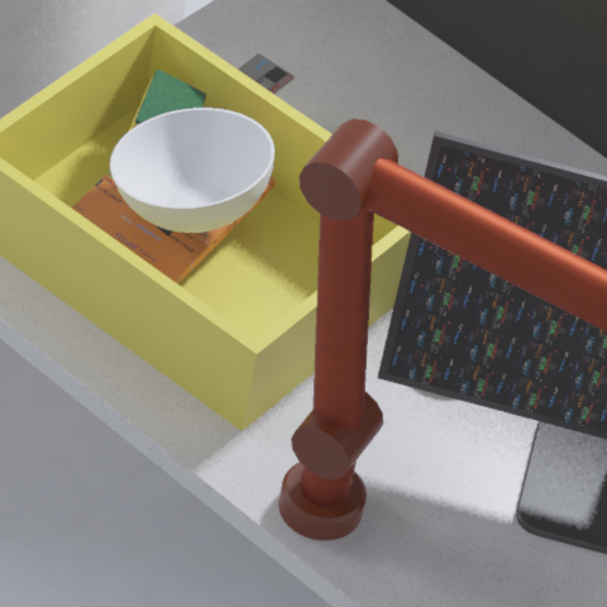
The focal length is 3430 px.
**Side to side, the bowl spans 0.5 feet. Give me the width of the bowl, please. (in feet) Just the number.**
0.5

